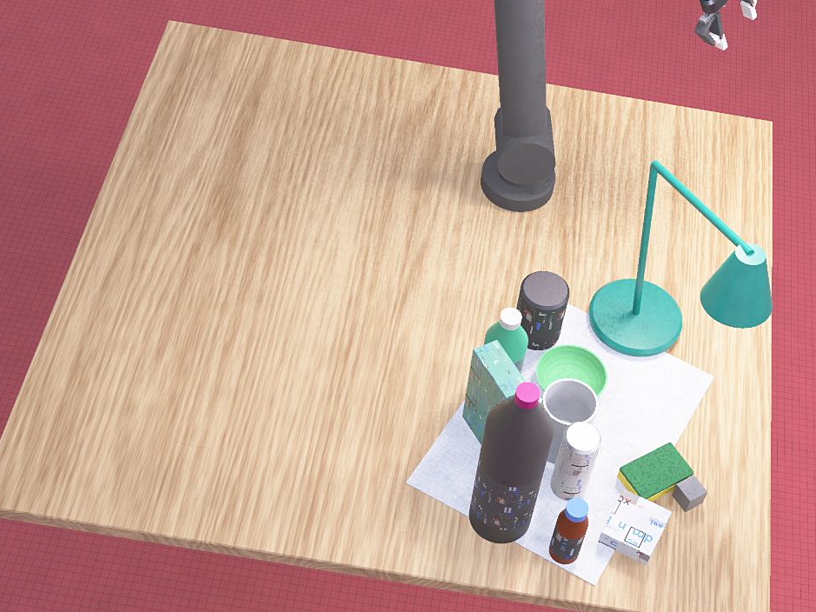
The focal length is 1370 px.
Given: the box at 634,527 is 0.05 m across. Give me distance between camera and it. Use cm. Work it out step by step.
Actual span = 5.0 cm (as stated)
Edges: (611, 514), (659, 538)
Span in the image = sqrt((659 - 611)^2 + (538 - 514)^2) = 54 px
Depth = focal length * actual span / span in the image = 1370 * 5.0 / 54 = 126.9 cm
